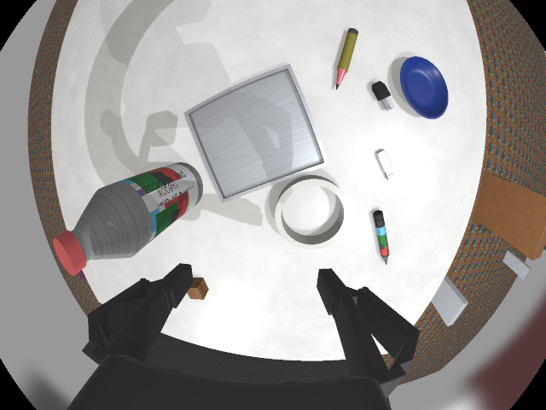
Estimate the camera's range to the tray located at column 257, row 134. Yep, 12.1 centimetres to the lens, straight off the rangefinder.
12.1 centimetres

